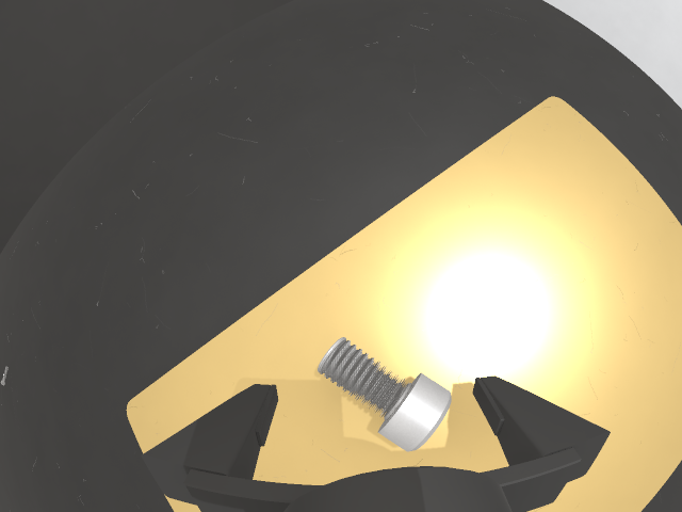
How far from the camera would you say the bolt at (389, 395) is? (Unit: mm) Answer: Approximately 114 mm
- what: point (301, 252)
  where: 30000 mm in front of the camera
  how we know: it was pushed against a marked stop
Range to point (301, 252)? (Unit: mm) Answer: About 169 mm, going by the photo. Is 30000 mm a typo?
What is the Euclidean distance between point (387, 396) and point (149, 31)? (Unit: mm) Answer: Approximately 515 mm
